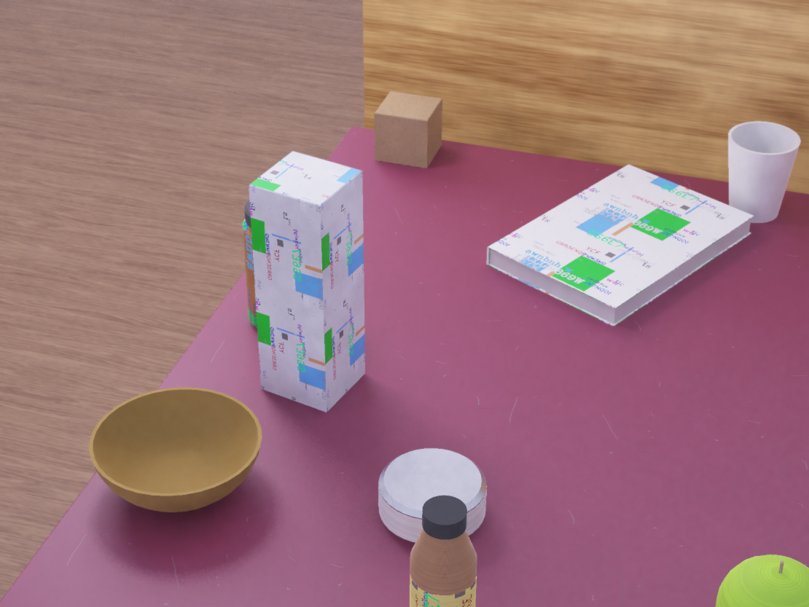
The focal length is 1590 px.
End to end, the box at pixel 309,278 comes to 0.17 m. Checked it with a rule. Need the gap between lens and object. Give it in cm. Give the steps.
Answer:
Physical size = 17.0 cm (as stated)
Opposite edges: (305, 154), (308, 405)
Size in the image = sqrt((308 - 305)^2 + (405 - 154)^2) = 251 px
Distance = focal length * physical size / size in the image = 1590 * 17.0 / 251 = 107.7 cm
